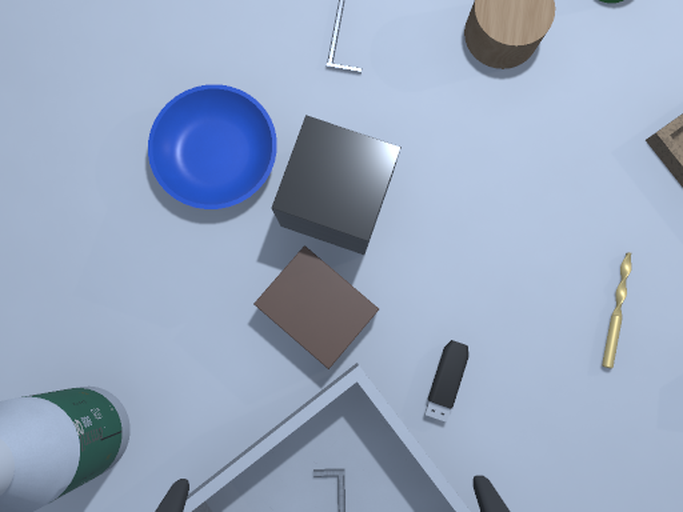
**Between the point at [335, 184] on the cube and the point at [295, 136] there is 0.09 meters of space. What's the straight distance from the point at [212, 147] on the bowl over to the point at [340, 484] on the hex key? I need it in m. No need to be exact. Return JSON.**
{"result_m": 0.26}

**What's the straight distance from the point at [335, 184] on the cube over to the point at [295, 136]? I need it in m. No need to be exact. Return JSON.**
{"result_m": 0.09}

